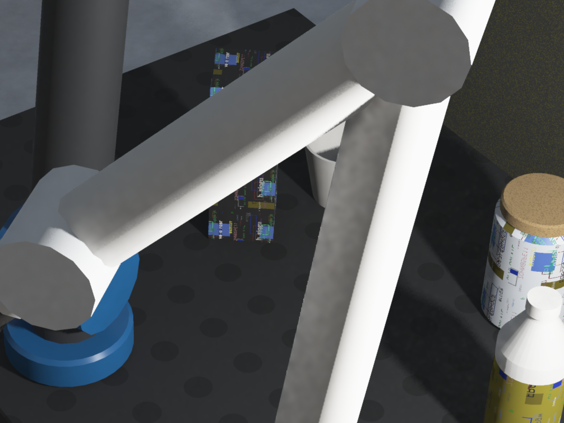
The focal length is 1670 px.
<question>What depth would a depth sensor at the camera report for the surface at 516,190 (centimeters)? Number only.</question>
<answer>158.9</answer>
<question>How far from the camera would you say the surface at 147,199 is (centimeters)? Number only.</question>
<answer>100.3</answer>
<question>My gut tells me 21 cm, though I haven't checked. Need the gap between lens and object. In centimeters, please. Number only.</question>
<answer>100.3</answer>
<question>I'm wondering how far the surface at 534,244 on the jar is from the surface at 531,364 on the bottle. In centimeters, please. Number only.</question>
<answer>16.1</answer>
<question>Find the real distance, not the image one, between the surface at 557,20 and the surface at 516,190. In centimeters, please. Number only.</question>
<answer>39.4</answer>
